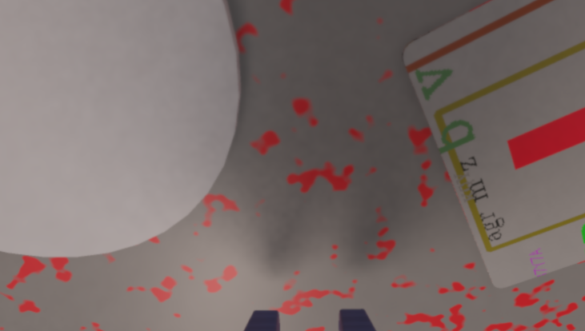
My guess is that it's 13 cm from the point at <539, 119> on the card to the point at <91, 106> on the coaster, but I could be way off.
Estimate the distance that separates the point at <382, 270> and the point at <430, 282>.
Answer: About 1.7 cm.
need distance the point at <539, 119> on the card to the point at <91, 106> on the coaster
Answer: About 10.1 cm.
